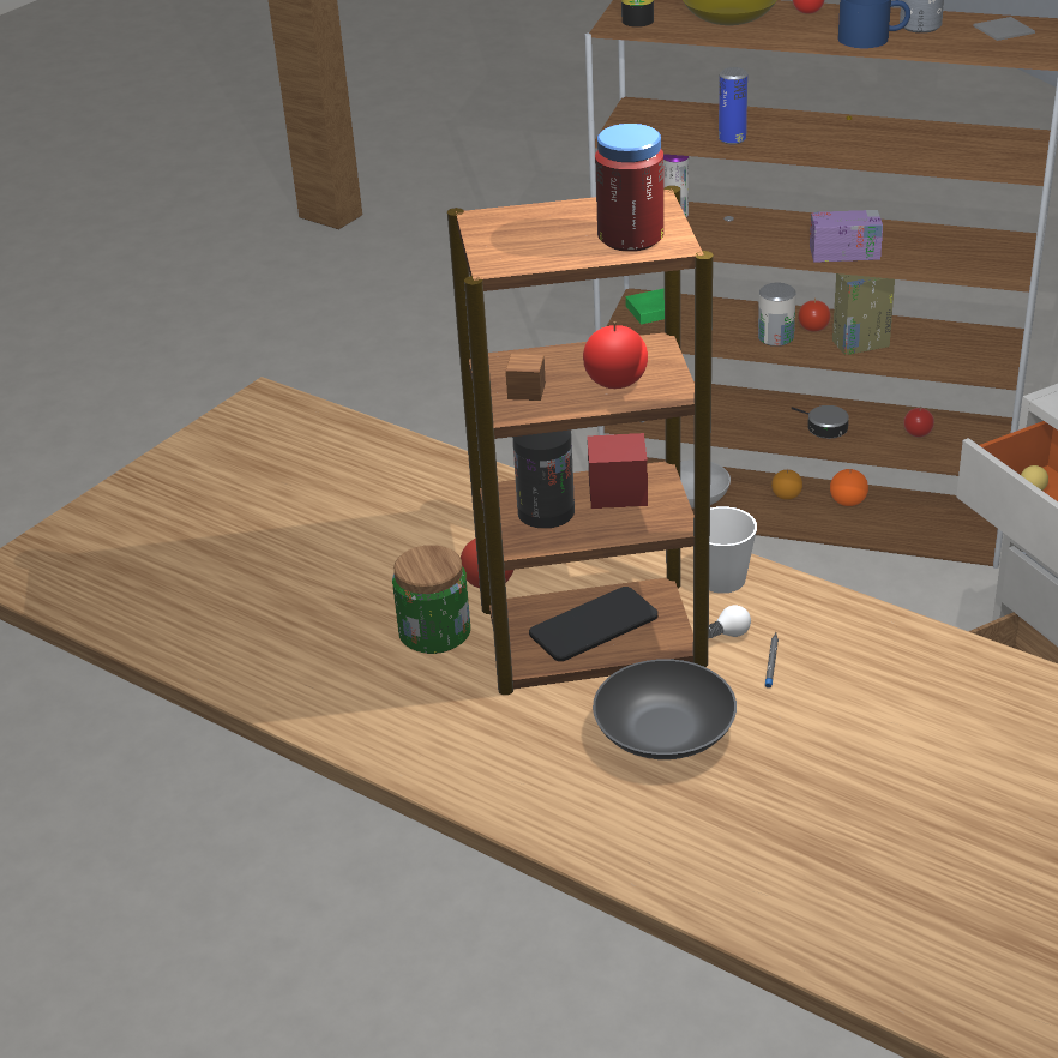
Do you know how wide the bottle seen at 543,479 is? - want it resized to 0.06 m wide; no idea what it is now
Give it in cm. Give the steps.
Distance ≈ 202.3 cm
Edges: (516, 482), (572, 478)
Size in pixels = √((572 - 516)² + (482 - 478)²) = 56 px
Focal length ≈ 1810 px
Actual size = distance × size in pixels / focal length = 202.3 × 56 / 1810 = 6.3 cm
